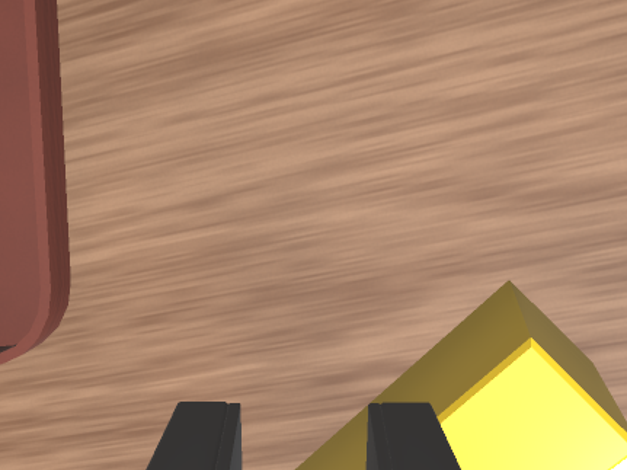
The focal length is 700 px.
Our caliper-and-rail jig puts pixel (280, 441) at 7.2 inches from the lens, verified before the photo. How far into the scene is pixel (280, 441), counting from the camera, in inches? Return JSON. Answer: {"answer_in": 7.2}
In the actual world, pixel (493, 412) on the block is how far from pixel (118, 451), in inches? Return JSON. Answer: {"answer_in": 4.4}
